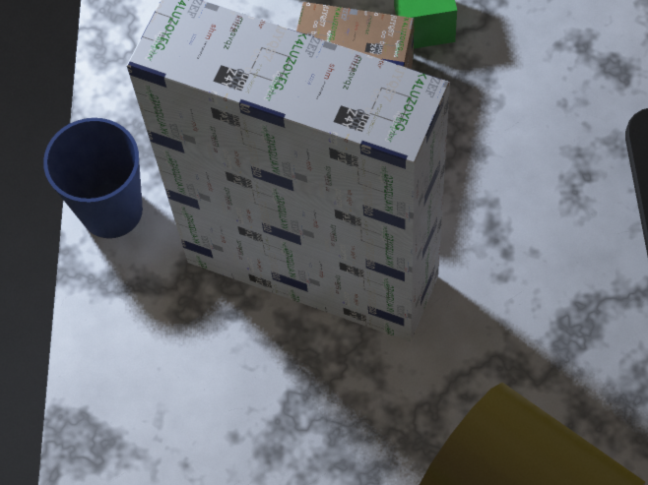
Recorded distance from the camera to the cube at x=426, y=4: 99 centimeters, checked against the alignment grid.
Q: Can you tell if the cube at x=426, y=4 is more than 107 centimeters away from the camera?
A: Nope
